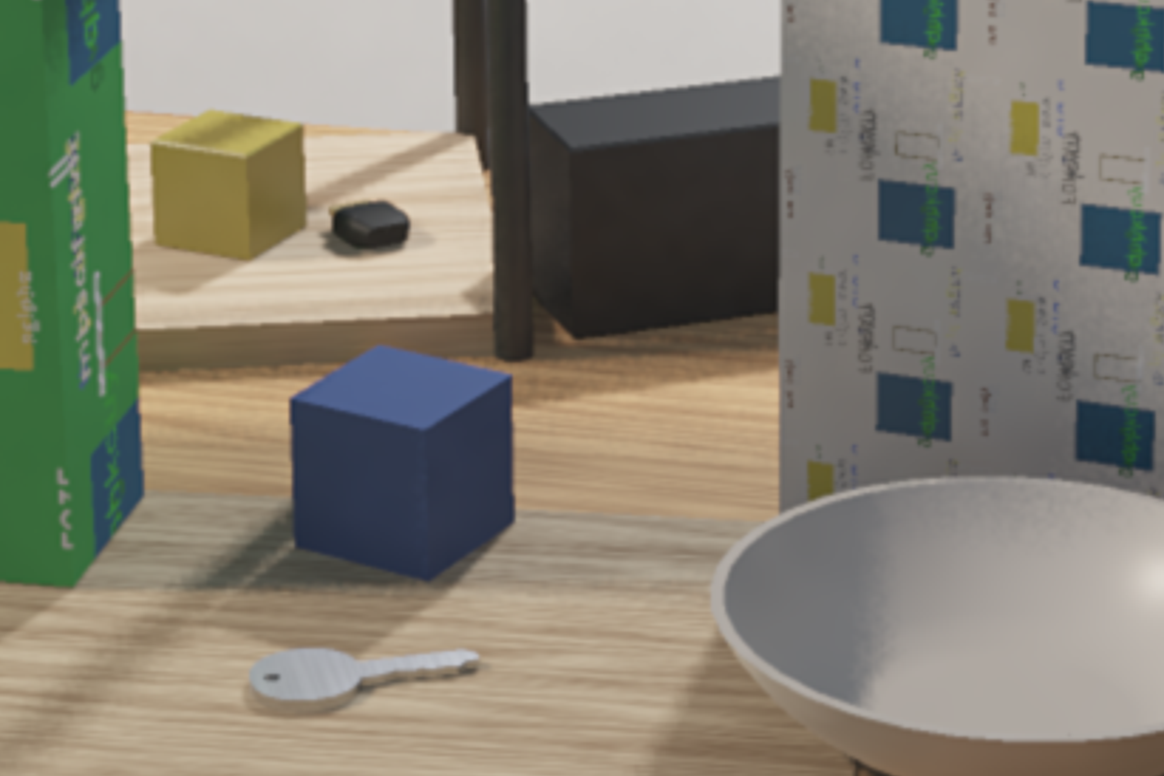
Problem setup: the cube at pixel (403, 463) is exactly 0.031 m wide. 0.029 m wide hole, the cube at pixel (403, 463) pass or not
no
